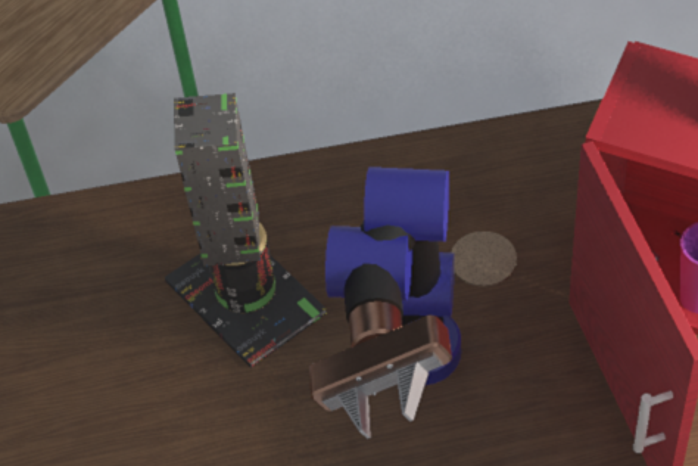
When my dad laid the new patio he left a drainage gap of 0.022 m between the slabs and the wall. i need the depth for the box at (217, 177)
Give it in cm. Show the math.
Real span ≈ 7.2 cm
Edge pixels: (184, 185), (249, 172)
Span in the image = √((249 - 184)² + (185 - 172)²) = 66 px
Focal length ≈ 1570 px
Distance from the camera = focal length × real span / span in the image = 1570 × 7.2 / 66 = 171.3 cm
